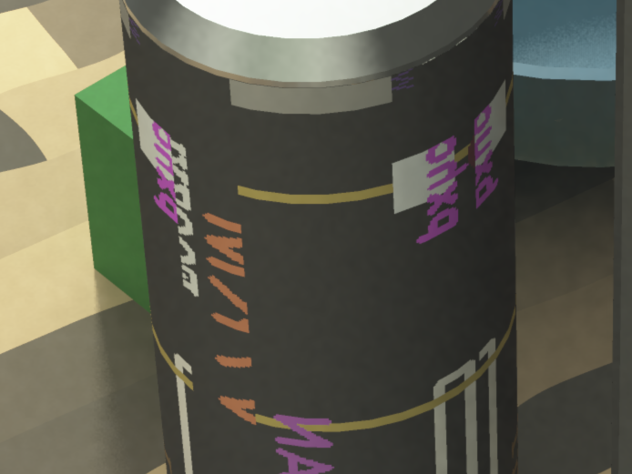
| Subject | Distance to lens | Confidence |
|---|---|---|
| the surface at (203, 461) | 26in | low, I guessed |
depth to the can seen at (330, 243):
20.5in
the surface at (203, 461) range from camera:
22.1in
